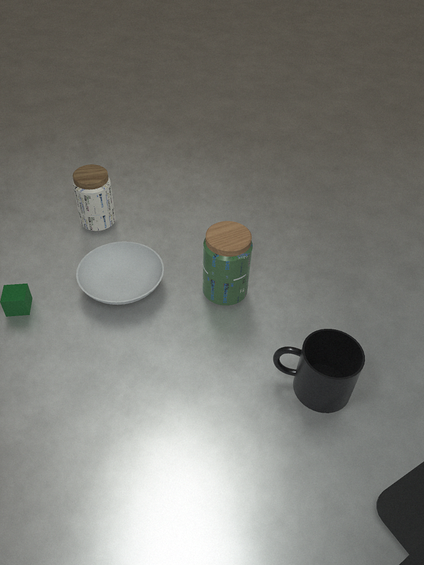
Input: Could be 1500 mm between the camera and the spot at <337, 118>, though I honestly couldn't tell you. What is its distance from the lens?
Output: 1329 mm.
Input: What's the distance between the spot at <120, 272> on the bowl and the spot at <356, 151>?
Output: 680 mm.
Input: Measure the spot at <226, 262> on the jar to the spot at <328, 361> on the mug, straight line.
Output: 217 mm.
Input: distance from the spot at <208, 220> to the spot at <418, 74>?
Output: 979 mm.
